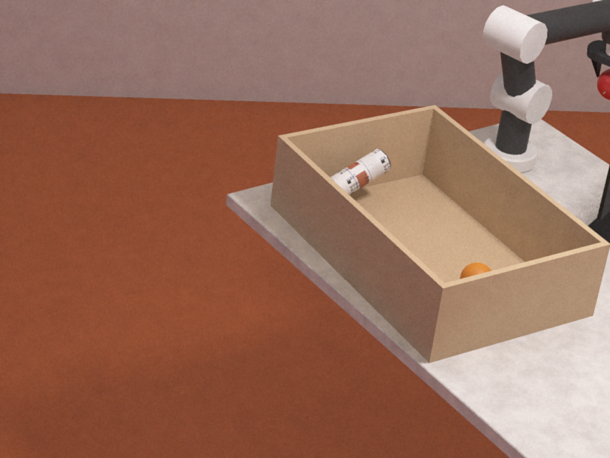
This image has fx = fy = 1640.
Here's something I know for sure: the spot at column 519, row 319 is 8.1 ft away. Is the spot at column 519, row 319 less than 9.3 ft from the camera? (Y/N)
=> Y
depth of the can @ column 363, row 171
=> Depth: 8.9 ft.
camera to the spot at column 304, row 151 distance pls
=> Depth: 8.9 ft.
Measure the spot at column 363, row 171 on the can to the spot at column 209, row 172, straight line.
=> I get 5.2 ft.
